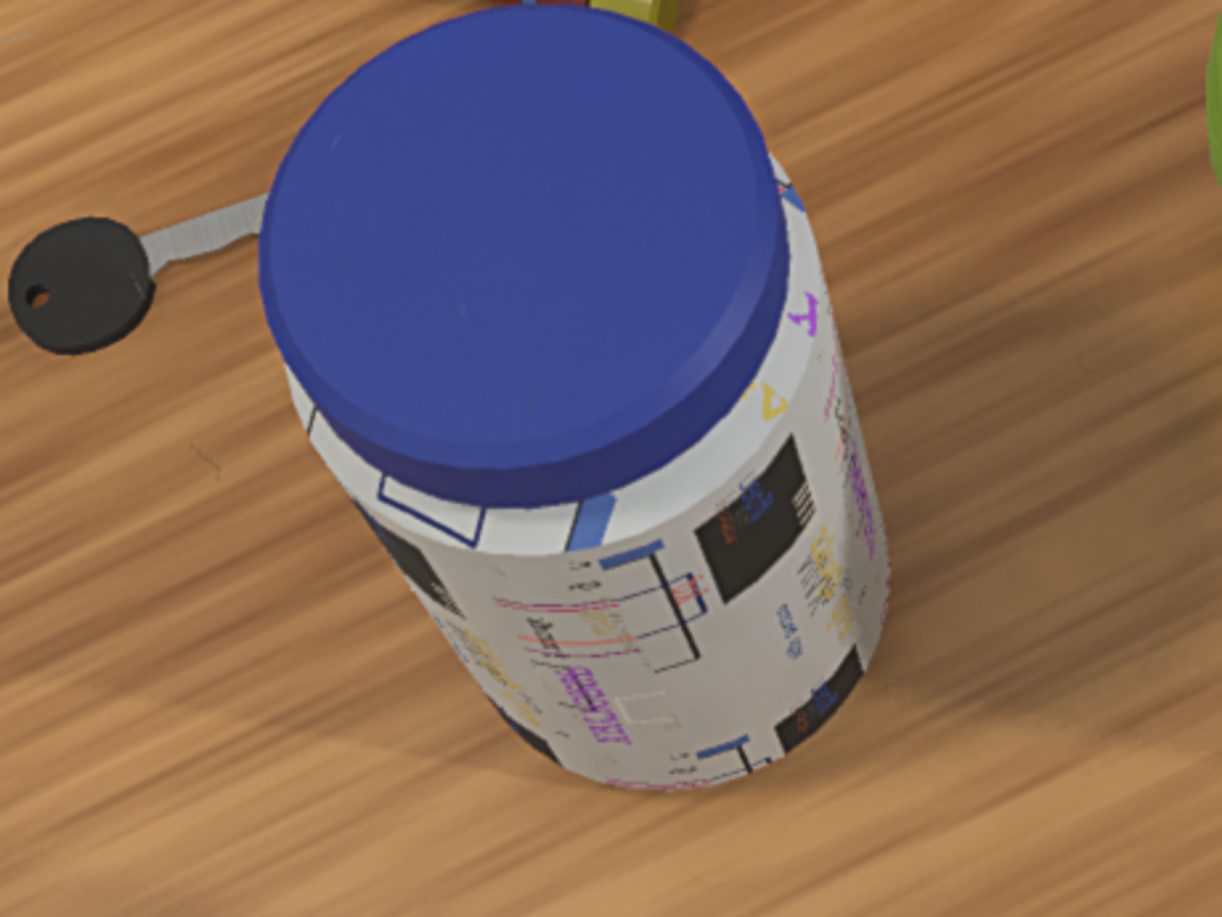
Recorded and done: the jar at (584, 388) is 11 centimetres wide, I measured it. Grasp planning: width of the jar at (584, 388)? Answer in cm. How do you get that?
True span = 11.0 cm (your figure)
No estimate is needed, so the answer is 11.0 cm.
